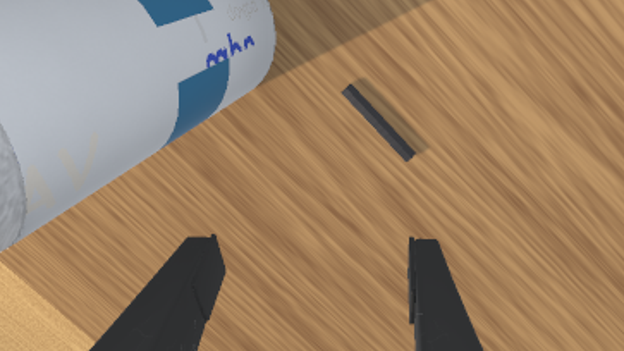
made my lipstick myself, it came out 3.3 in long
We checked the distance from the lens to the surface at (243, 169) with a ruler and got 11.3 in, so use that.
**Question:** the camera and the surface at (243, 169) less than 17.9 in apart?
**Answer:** yep

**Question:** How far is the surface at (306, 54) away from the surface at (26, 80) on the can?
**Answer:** roughly 5.2 in

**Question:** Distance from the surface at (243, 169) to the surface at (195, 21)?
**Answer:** roughly 4.7 in

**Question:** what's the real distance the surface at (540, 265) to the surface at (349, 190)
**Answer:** roughly 4.2 in

